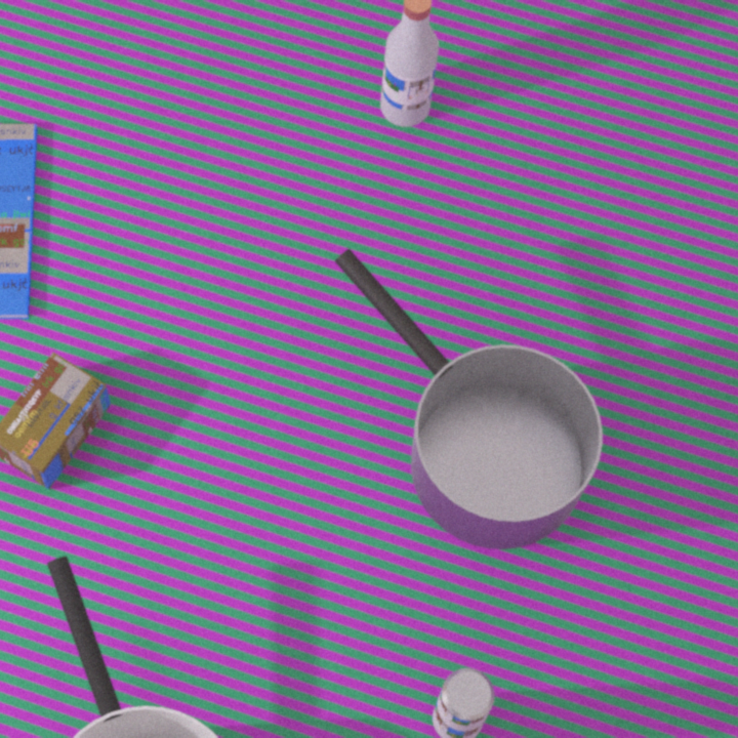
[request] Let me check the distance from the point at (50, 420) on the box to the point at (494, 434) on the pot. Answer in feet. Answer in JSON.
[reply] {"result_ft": 1.6}
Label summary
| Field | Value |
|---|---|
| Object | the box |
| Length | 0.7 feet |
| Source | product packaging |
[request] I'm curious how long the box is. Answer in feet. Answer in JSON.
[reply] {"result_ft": 0.7}
